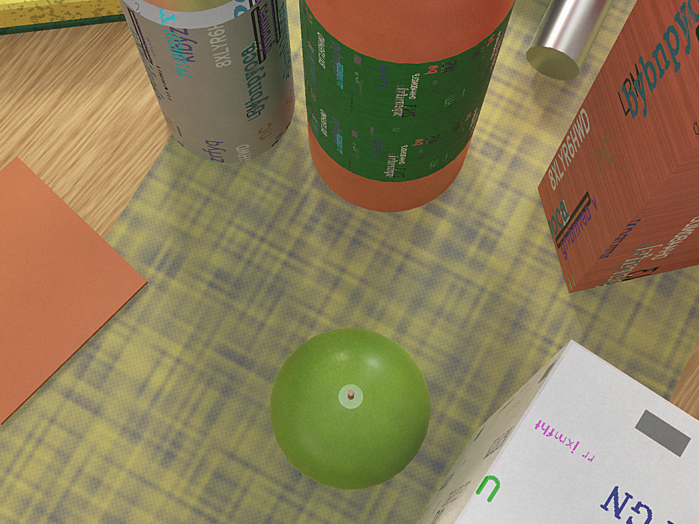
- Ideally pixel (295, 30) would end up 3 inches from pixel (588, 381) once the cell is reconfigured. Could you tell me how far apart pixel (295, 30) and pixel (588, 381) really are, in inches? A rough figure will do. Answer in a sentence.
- Going straight from pixel (295, 30) to pixel (588, 381) covers 12 inches.
